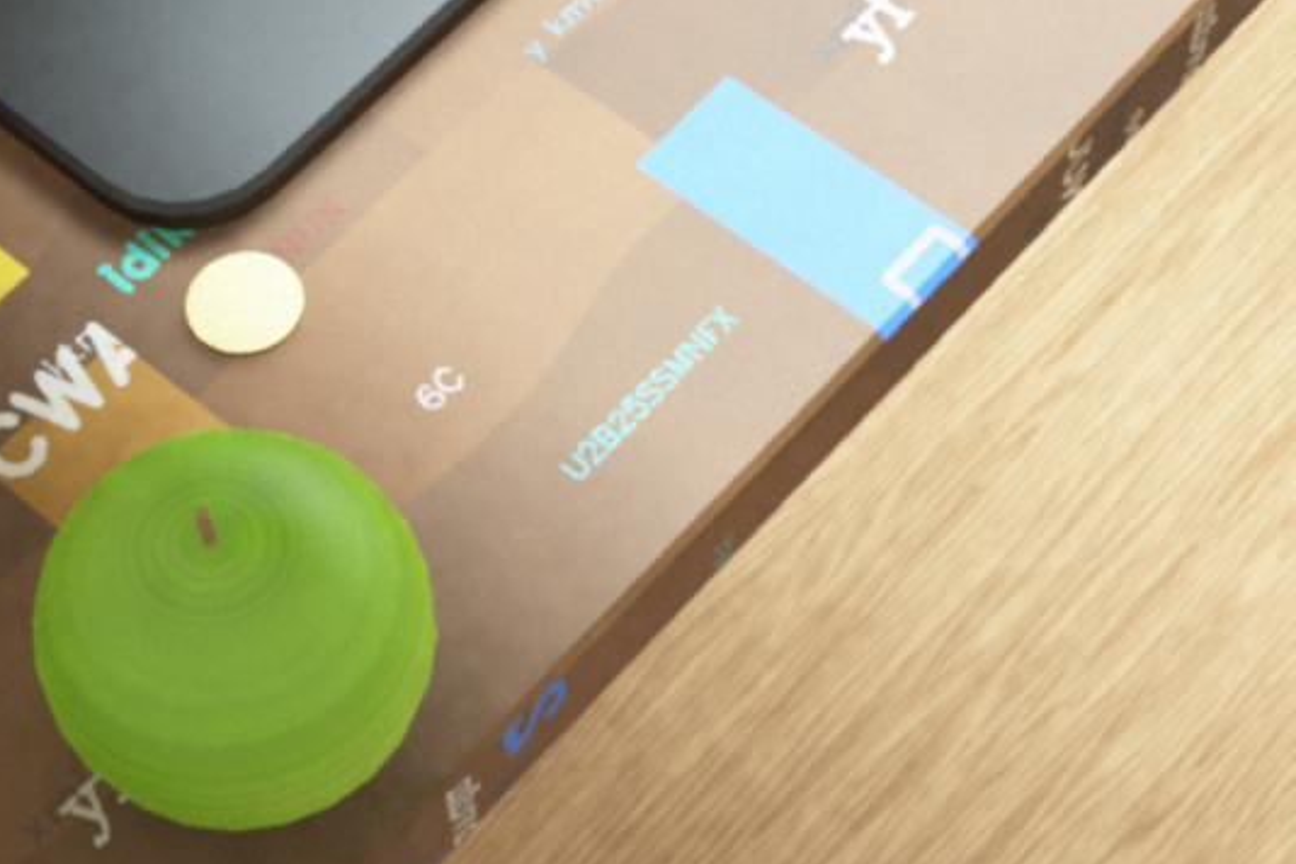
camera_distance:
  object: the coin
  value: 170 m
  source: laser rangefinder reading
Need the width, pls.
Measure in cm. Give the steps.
170 m can't be right, so I'll go by the picture.
Distance ~ 62.9 cm
Edge pixels: (188, 304), (302, 304)
Apparent size = 302 - 188 = 114 px
Focal length ~ 3030 px
Actual size = distance * apparent size / focal length = 62.9 * 114 / 3030 = 2.4 cm
